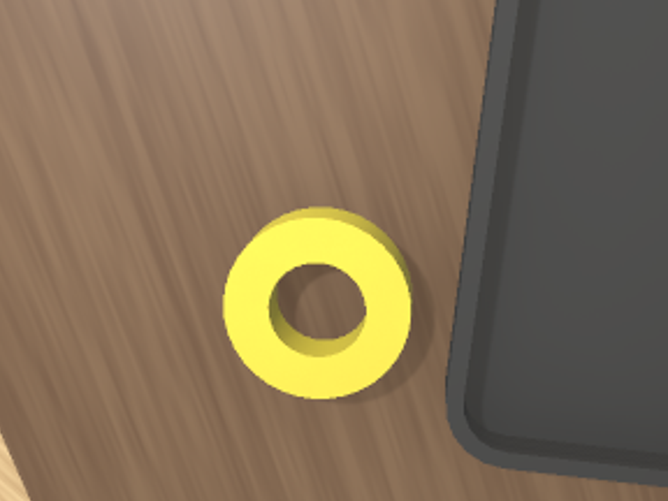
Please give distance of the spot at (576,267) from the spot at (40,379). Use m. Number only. 0.191
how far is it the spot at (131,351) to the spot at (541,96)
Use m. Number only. 0.165
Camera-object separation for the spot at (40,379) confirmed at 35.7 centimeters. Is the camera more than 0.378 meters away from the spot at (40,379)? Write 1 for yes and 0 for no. 0
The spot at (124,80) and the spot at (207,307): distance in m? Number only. 0.073
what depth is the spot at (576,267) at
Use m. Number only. 0.329
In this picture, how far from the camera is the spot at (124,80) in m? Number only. 0.334
